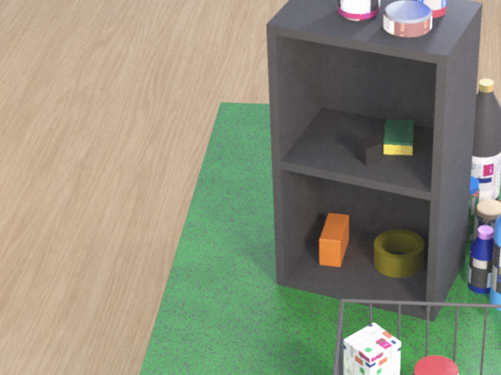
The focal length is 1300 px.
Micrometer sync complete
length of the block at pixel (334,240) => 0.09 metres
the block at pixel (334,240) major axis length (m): 0.09
